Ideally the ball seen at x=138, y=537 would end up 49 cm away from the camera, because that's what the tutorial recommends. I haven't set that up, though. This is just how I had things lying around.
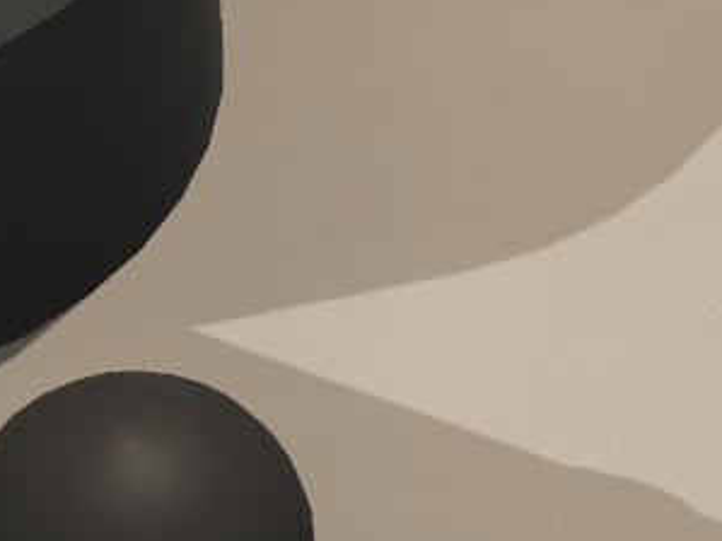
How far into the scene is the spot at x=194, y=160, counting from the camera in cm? 43.4
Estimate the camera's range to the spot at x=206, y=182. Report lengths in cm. 43.5
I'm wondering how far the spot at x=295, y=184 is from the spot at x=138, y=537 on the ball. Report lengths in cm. 9.4
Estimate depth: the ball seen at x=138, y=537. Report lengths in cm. 34.9
